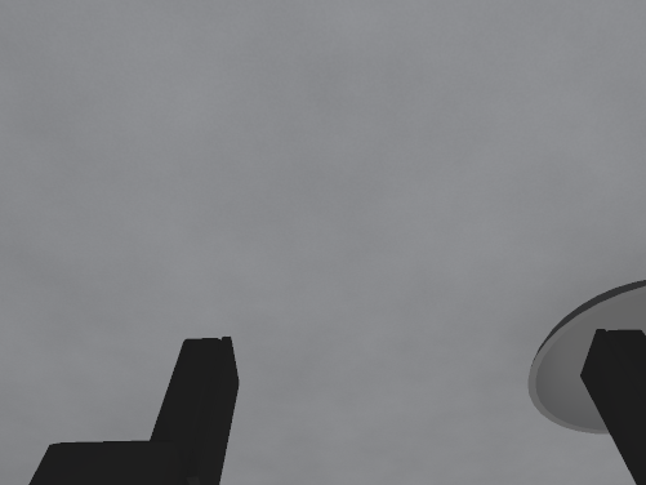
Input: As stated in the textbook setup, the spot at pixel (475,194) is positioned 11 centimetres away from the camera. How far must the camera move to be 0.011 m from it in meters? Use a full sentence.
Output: It works out to 0.099 m.
